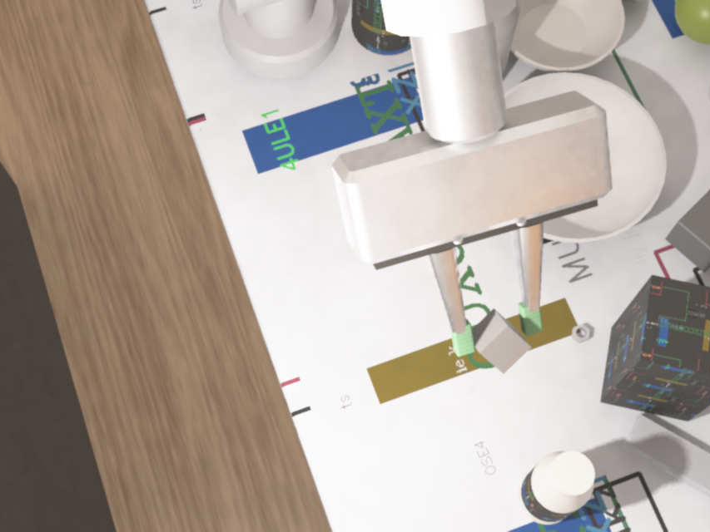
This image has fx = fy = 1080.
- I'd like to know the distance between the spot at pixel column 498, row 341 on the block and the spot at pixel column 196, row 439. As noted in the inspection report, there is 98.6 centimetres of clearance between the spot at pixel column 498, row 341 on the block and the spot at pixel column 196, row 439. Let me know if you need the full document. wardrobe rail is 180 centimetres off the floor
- 98.6 centimetres
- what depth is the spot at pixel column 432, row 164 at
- ~51.7 centimetres
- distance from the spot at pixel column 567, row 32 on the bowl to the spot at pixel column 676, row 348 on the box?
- ~35.7 centimetres
